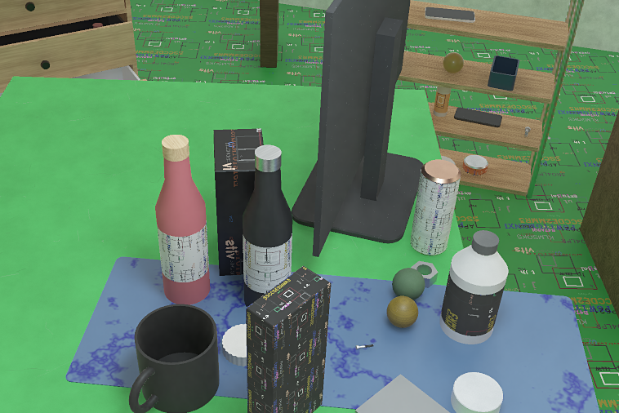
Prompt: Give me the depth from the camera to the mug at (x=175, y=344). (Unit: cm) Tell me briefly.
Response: Looks like 91.6 cm.

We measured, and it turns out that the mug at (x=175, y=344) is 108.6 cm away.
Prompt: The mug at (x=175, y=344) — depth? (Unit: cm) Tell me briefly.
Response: Based on your figure, 108.6 cm.

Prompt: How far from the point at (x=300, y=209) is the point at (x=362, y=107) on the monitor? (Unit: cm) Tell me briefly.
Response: Straight line: 23.1 cm.

